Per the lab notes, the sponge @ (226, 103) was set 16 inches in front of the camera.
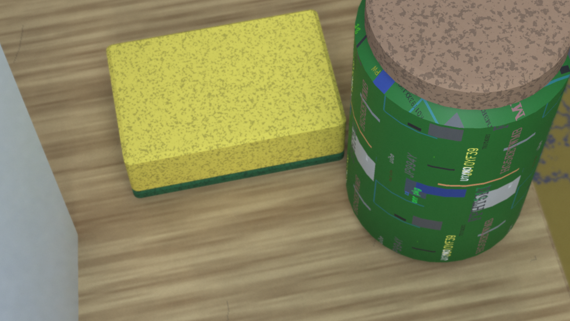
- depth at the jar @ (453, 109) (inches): 12.6
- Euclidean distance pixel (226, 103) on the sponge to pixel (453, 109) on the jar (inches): 4.3
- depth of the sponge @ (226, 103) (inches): 16
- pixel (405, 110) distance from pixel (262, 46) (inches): 4.2
